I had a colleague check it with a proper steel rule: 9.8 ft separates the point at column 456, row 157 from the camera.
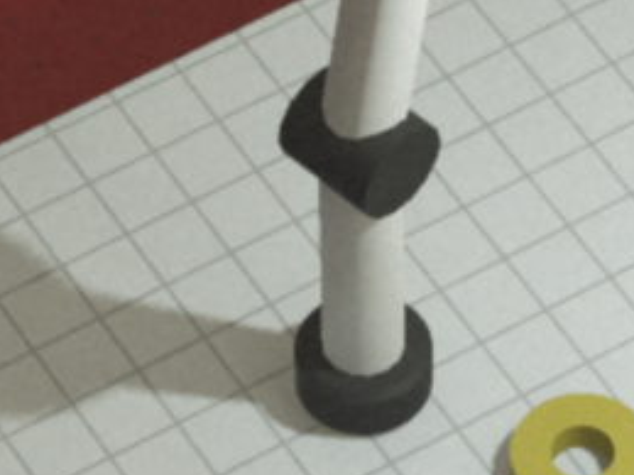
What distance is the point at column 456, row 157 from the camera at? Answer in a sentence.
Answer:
The z-distance from the camera to the point at column 456, row 157 is 9.8 ft.
